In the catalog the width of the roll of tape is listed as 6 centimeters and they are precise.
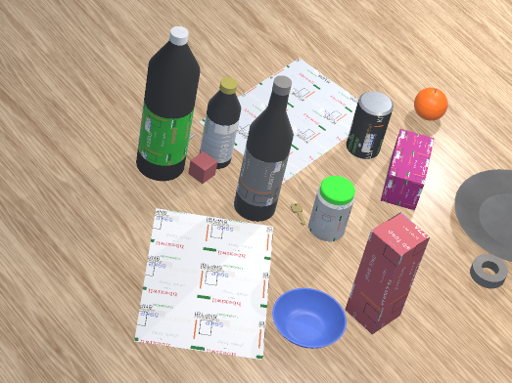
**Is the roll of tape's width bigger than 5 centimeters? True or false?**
True

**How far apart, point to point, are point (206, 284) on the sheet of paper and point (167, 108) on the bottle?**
30 centimeters

